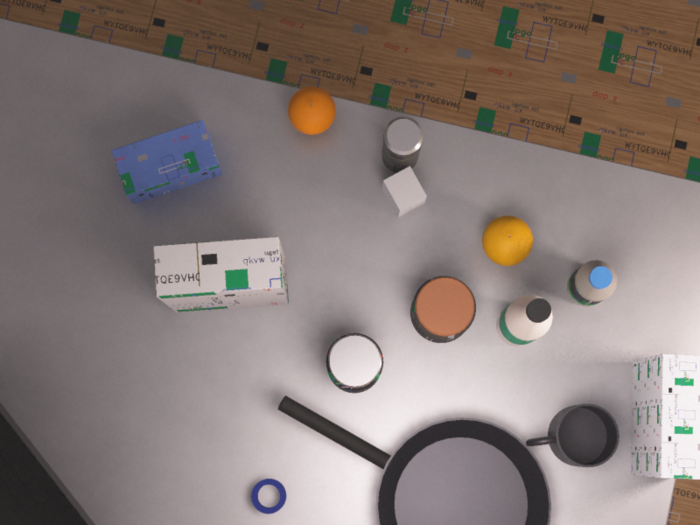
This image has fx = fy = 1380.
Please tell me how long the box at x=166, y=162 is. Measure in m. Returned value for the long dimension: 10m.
I think there's been a mix-up: it looks like 0.13m, not 10m.

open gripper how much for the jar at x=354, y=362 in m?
0.07m.

